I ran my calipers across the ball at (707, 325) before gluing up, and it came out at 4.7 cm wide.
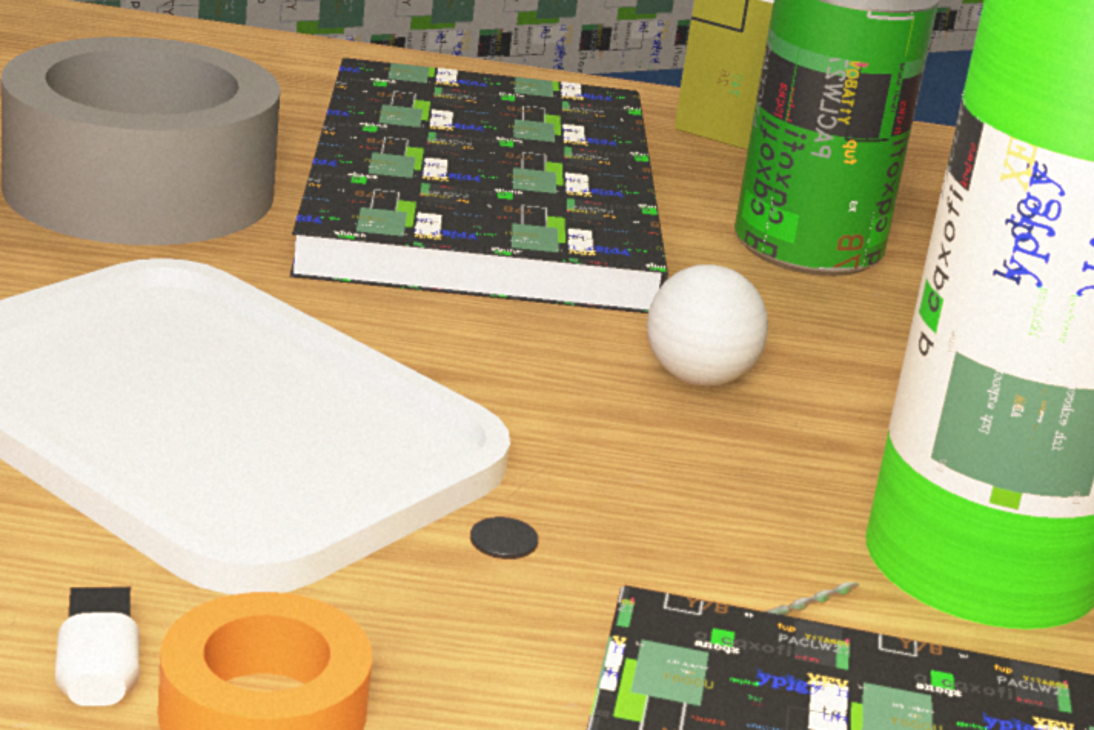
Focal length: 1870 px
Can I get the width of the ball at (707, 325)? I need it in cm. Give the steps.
Real size = 4.7 cm, as given
No estimate is needed, so the answer is 4.7 cm.
